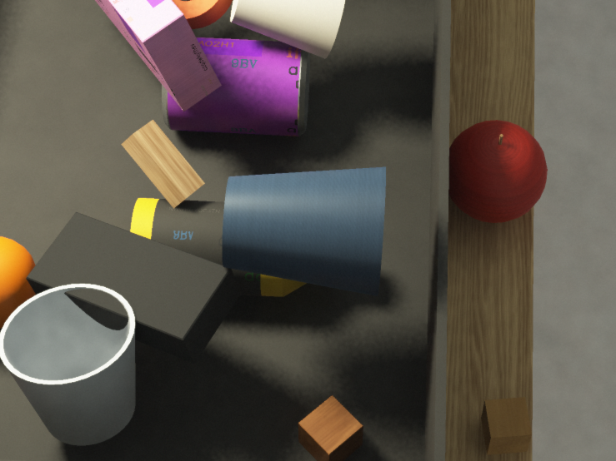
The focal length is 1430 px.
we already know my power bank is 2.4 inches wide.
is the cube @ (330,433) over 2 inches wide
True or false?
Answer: False
